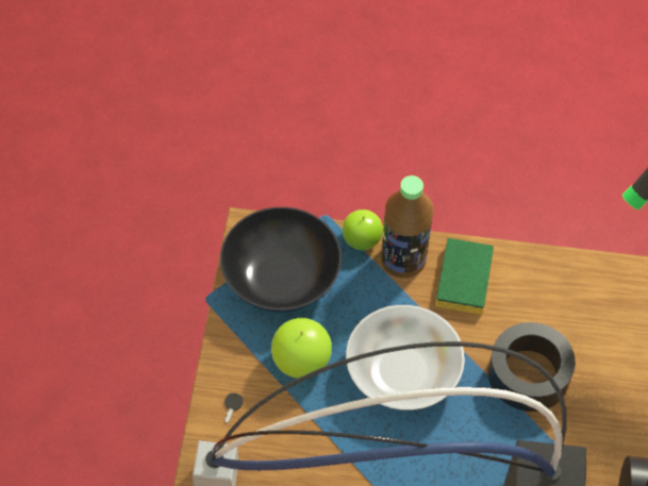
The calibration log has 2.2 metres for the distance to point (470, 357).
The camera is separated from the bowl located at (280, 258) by 2.28 metres.
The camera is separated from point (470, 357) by 2.2 metres.
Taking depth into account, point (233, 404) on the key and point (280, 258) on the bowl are 0.26 metres apart.
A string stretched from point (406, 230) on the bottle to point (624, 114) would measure 1.43 metres.
